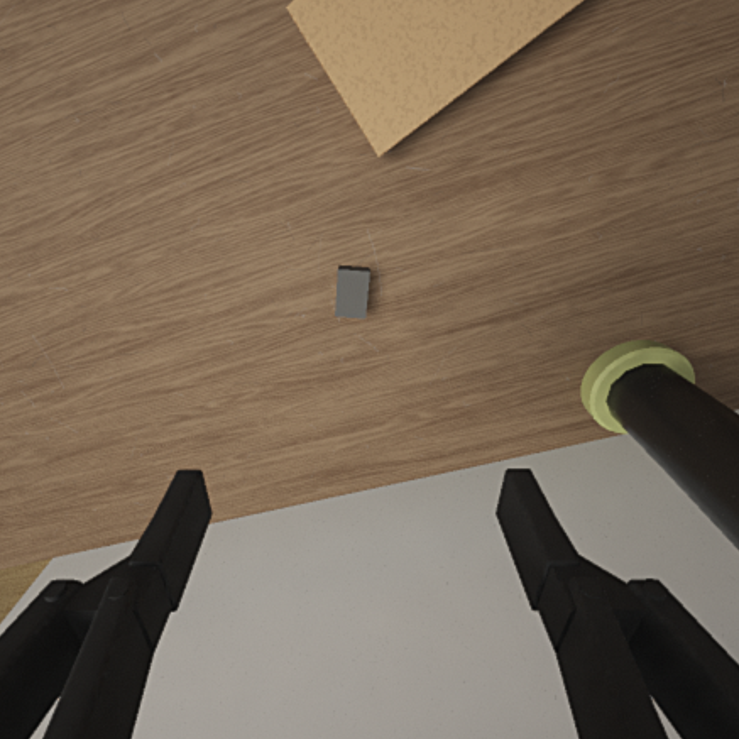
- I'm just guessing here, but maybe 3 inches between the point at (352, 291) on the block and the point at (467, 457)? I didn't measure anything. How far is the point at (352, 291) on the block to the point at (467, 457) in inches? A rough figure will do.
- From the point at (352, 291) on the block to the point at (467, 457) it is 9 inches.
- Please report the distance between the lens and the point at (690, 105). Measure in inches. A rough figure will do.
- The z-distance from the camera to the point at (690, 105) is 11 inches.
